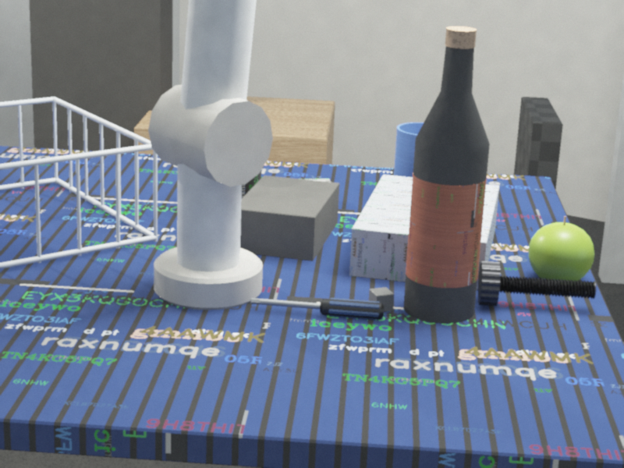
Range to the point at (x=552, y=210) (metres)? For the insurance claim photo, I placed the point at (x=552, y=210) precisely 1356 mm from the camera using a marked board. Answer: 1.356
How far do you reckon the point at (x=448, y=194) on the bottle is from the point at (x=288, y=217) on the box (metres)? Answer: 0.211
